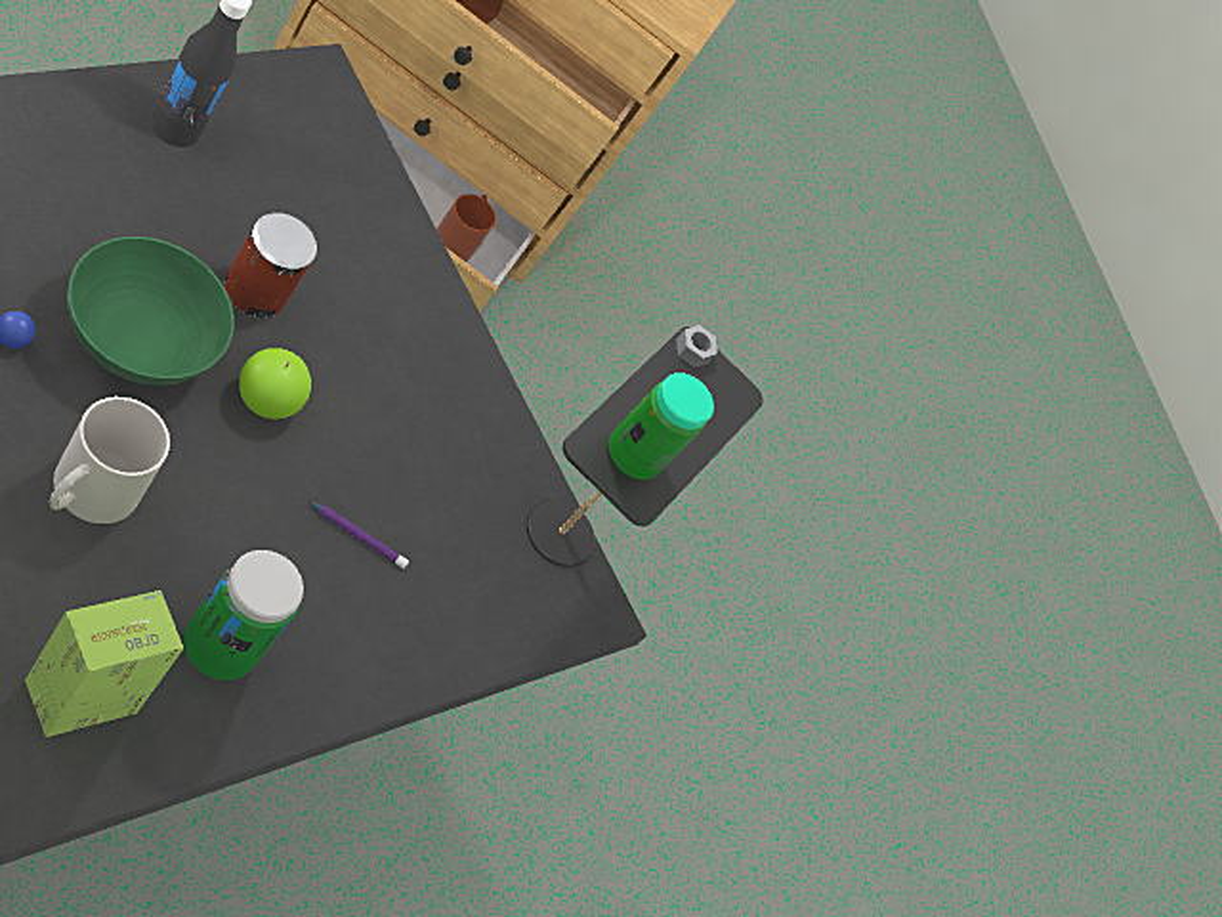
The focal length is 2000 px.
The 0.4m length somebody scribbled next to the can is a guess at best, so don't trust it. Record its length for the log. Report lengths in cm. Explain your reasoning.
Distance ≈ 224.1 cm
Opposite edges: (243, 312), (297, 218)
Size in pixels = √((297 - 243)² + (312 - 218)²) = 108 px
Physical size = distance · size in pixels / focal length = 224.1 · 108 / 2000 = 12.1 cm
